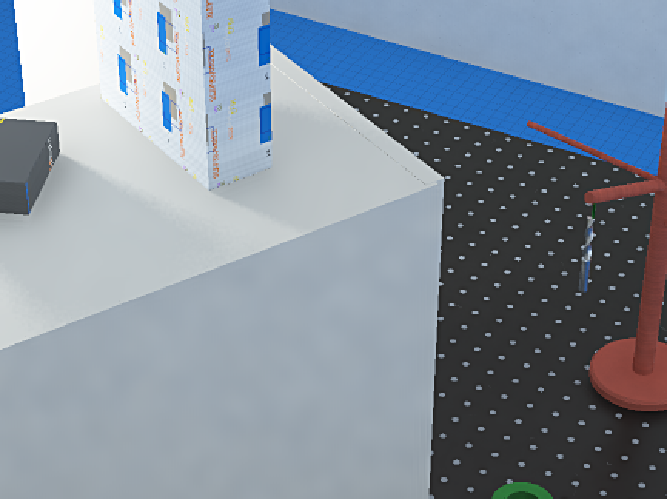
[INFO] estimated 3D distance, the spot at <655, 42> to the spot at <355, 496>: 8.1 ft.
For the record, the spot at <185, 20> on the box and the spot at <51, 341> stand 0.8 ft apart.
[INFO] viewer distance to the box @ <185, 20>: 4.1 ft.
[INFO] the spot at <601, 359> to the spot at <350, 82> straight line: 7 ft.
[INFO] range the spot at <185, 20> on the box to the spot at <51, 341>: 0.8 ft.
